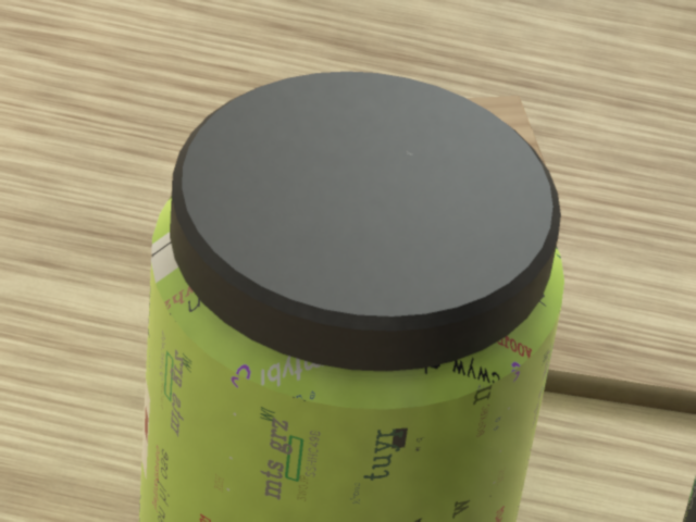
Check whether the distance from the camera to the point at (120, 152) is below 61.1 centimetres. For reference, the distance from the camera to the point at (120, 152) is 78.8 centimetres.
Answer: No
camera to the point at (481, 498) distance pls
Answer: 59.5 centimetres
